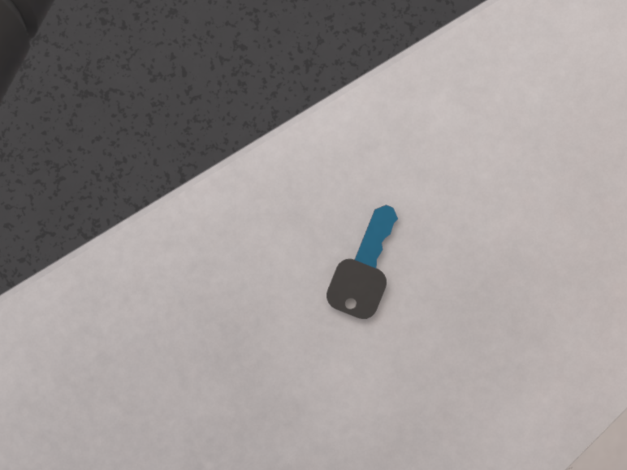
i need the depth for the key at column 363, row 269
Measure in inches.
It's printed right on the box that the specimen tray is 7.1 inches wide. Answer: roughly 40.6 inches
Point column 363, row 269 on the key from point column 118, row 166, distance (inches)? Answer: roughly 28 inches
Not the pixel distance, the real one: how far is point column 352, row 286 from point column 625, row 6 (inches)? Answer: roughly 5.4 inches
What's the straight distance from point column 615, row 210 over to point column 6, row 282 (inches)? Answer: roughly 29.6 inches
